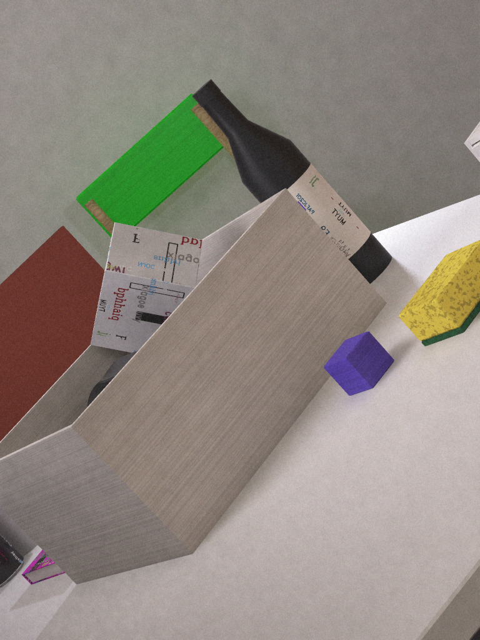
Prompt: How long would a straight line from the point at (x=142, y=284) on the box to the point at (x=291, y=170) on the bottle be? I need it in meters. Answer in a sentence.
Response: The direct distance between the point at (x=142, y=284) on the box and the point at (x=291, y=170) on the bottle works out to 0.24 metres.

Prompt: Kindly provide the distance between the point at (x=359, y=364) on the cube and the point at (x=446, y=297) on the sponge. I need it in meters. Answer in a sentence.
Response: Measured in 3D, the distance from the point at (x=359, y=364) on the cube to the point at (x=446, y=297) on the sponge is 0.12 metres.

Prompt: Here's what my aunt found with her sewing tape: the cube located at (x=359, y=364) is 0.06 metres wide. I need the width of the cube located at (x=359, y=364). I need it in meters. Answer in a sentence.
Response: The span of the cube located at (x=359, y=364) from edge to edge is 0.06 metres.

